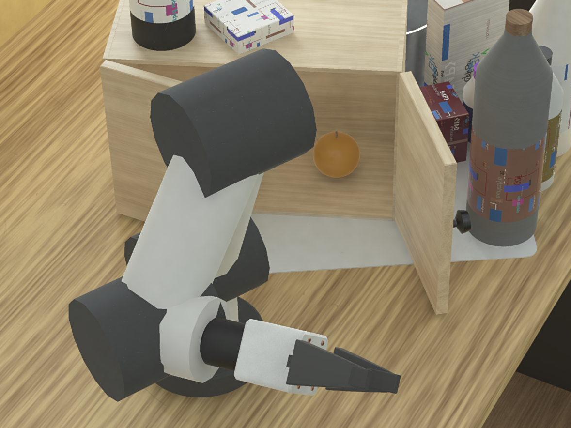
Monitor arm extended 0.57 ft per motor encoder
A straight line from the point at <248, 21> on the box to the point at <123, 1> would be 0.6 ft long.
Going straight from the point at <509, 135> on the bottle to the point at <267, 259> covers 1.1 ft.
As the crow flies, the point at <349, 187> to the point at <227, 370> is 1.2 ft.
